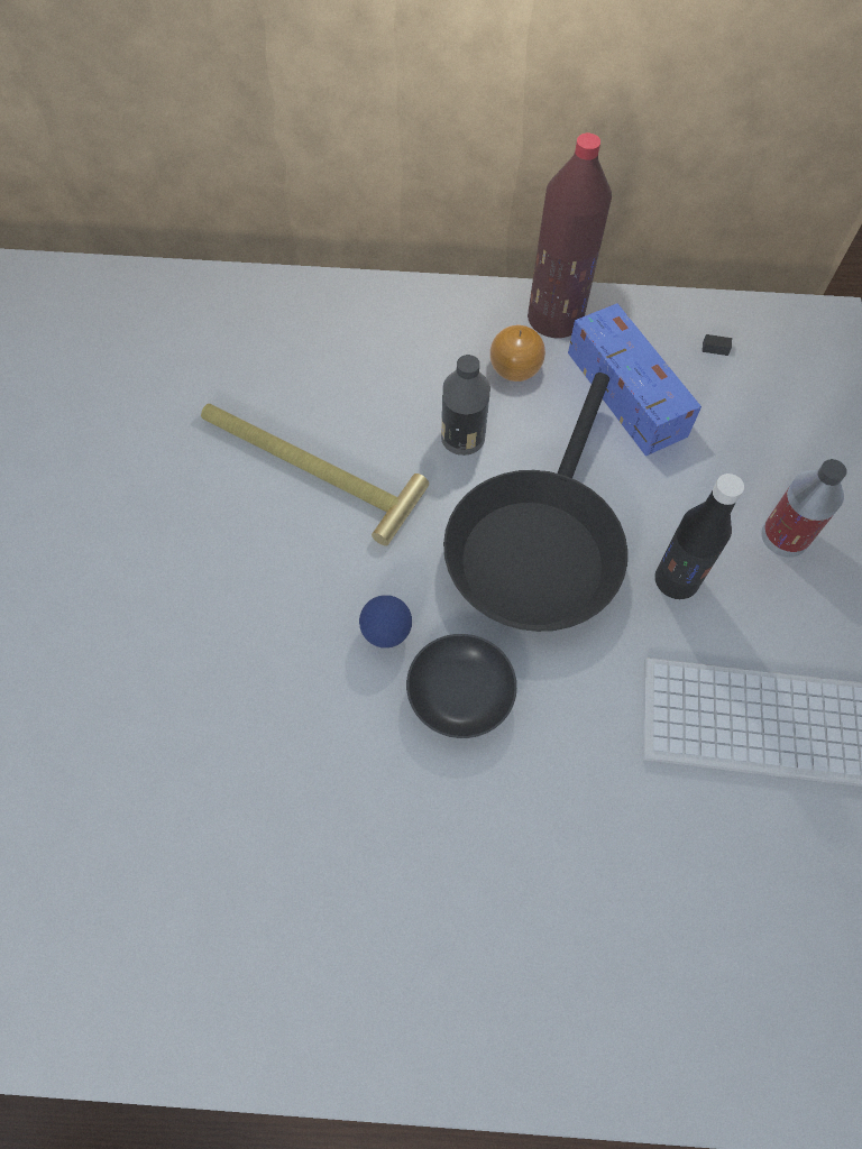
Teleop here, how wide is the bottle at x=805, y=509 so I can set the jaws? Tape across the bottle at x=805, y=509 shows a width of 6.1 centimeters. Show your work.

Actual span = 6.1 cm (from the question)
There's nothing to calculate: the width is 6.1 cm.
